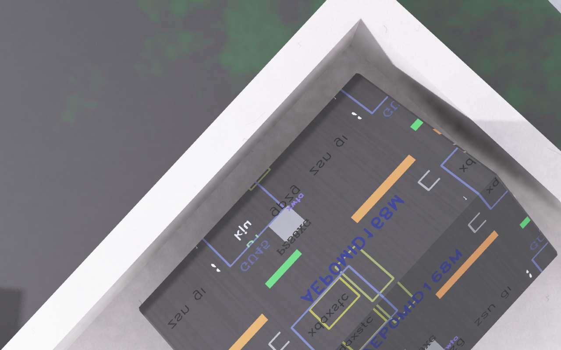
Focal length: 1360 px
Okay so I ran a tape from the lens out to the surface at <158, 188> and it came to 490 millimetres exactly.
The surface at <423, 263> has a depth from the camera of 463 millimetres.
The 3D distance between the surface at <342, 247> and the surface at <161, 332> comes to 77 millimetres.
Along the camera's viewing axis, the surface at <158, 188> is 490 millimetres out.
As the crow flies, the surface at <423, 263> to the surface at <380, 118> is 64 millimetres.
